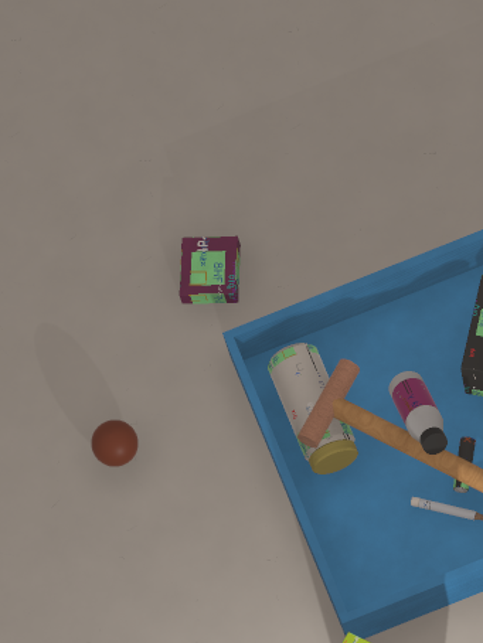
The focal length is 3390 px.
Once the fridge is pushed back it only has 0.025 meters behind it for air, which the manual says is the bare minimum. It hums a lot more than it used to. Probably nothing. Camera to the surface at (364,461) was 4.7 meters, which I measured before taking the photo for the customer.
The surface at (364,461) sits 4.7 meters from the camera.
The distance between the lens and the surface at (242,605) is 4.64 meters.
